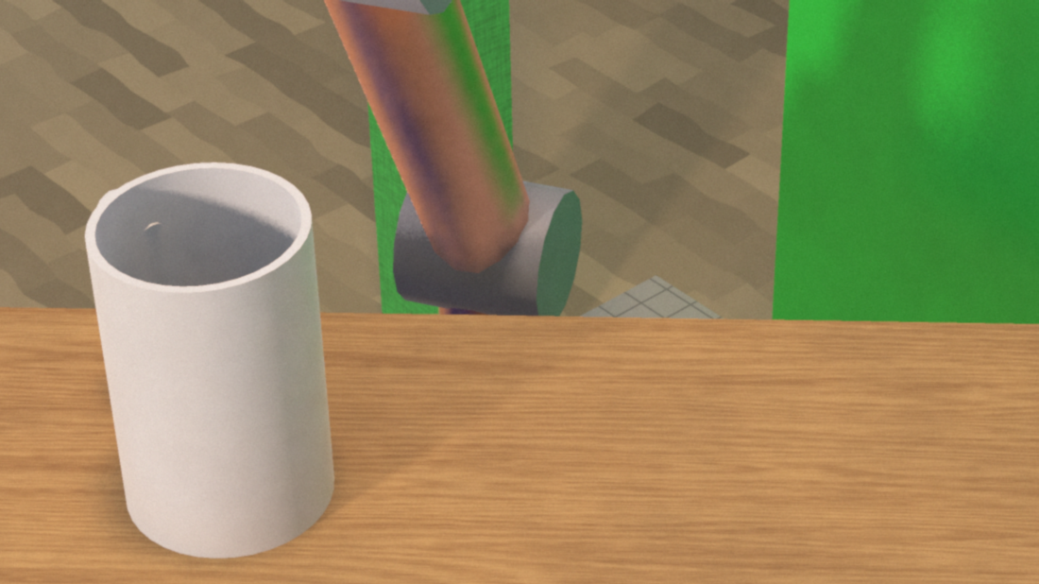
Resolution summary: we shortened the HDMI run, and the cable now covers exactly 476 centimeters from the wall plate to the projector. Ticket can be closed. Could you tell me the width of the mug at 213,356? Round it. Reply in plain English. Edge to edge, the mug at 213,356 spans 7 centimeters.
